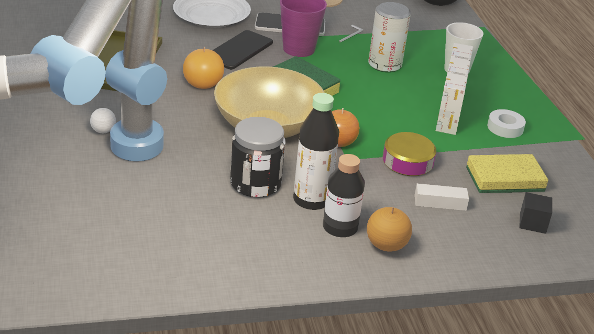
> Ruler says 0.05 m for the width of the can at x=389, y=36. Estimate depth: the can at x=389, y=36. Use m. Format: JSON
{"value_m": 1.36}
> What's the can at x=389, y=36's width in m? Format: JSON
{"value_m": 0.05}
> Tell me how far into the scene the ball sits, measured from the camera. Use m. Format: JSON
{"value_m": 1.2}
